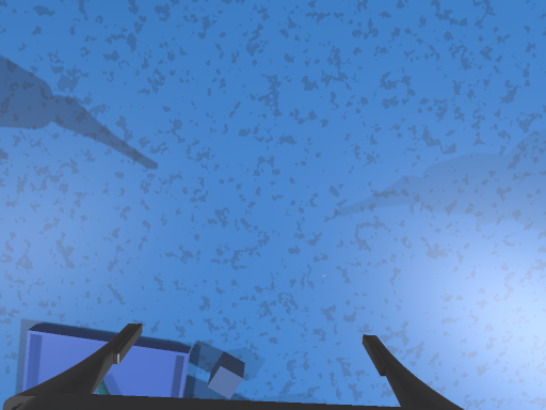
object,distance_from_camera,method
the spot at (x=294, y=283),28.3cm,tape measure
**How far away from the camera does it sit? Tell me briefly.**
The camera is 28.3cm from the spot at (x=294, y=283).

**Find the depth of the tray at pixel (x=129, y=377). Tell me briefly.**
28.7cm.

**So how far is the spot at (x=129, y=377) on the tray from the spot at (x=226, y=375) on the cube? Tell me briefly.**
I get 8.9cm.

